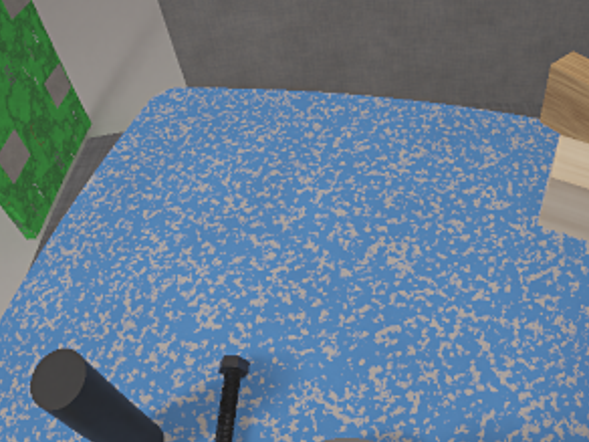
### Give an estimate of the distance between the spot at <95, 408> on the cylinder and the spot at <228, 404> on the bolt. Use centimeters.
~6.4 centimeters

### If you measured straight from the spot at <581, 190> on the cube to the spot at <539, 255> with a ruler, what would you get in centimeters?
~4.1 centimeters

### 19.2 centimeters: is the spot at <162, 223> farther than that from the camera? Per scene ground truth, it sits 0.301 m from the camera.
yes

